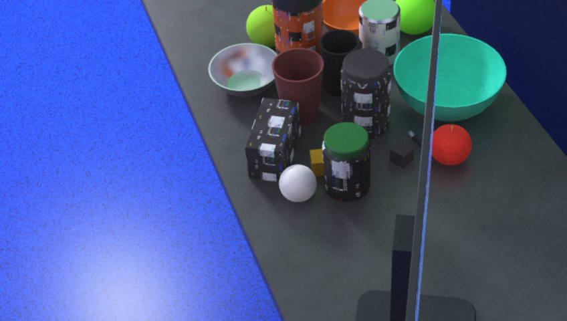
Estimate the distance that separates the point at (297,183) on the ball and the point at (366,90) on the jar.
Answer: 0.6 ft
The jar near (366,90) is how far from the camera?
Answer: 5.1 ft
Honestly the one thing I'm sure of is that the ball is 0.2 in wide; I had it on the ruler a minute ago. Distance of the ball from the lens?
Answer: 5 ft
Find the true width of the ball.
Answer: It looks closer to 0.2 ft, so I'd double-check that 0.2 in.
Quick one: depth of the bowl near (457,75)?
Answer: 5.7 ft
